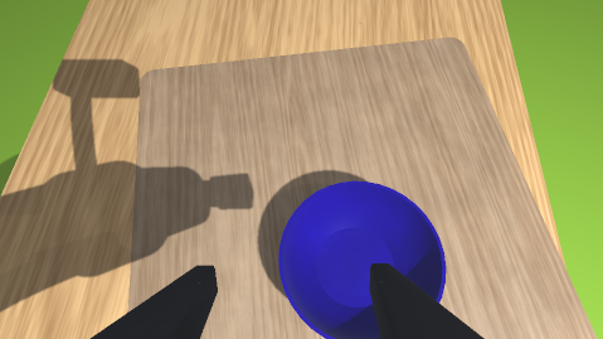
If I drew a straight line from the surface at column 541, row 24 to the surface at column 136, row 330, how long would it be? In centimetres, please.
About 161.9 centimeters

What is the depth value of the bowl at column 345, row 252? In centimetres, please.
About 30.5 centimeters

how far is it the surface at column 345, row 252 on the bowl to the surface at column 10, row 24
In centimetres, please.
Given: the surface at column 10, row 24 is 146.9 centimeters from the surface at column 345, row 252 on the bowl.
146.9 centimeters

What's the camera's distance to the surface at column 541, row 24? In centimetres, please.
About 118.3 centimeters

